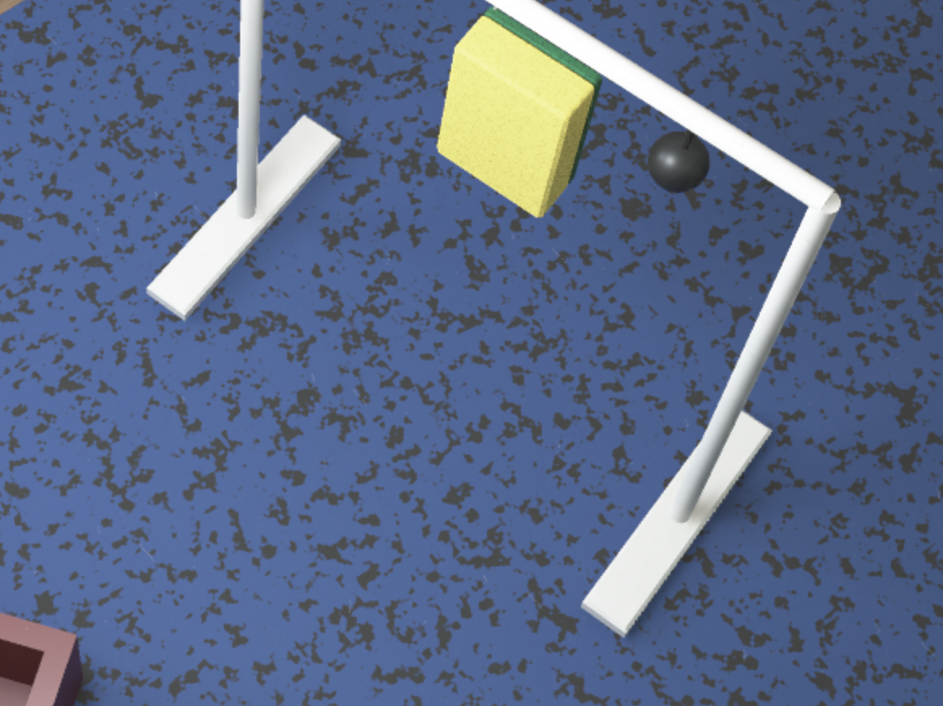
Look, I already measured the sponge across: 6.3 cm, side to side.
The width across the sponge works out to 6.3 cm.
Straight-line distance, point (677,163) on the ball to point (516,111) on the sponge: 6.6 cm.
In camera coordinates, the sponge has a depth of 92.1 cm.
